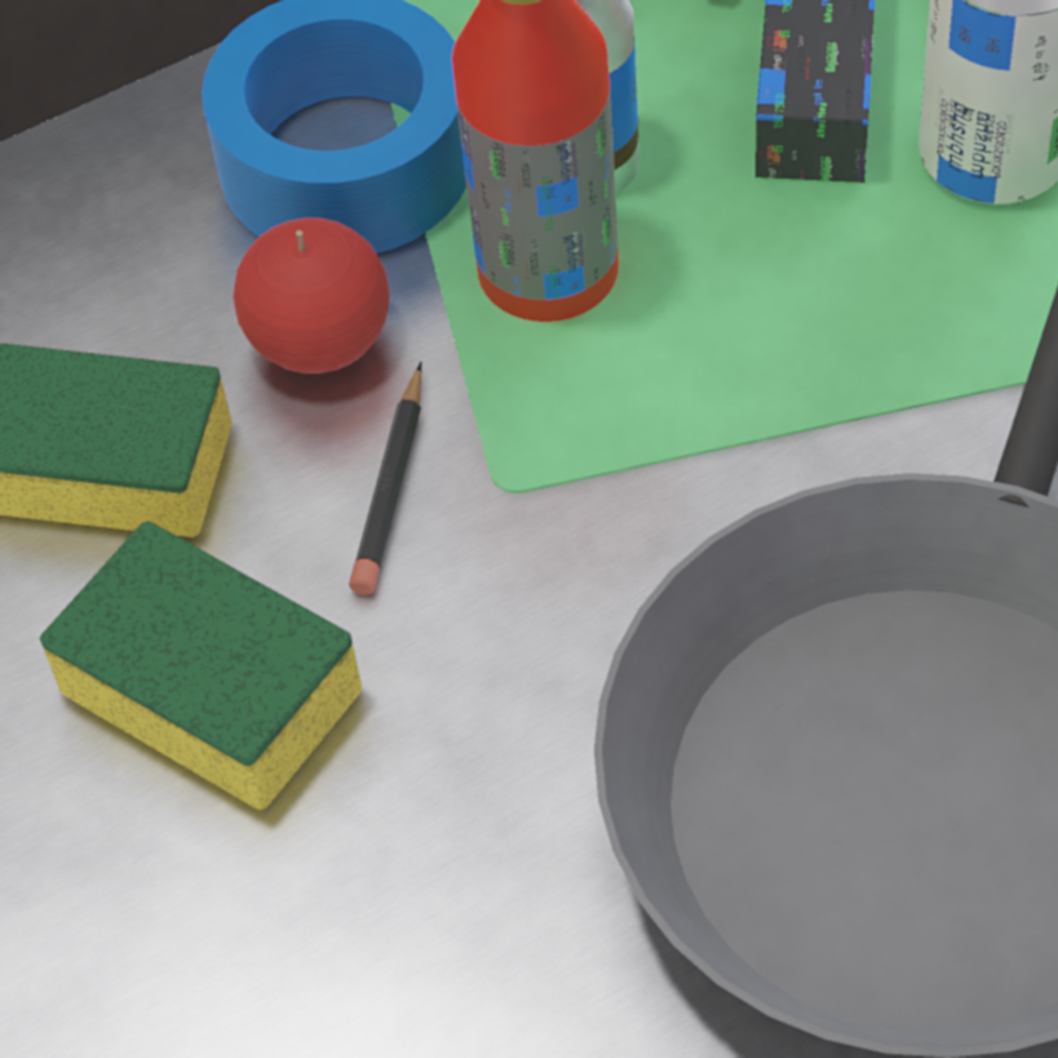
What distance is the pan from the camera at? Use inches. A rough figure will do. 41 inches.
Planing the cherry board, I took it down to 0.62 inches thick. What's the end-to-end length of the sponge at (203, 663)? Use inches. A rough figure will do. 4 inches.
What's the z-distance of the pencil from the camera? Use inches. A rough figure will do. 43 inches.
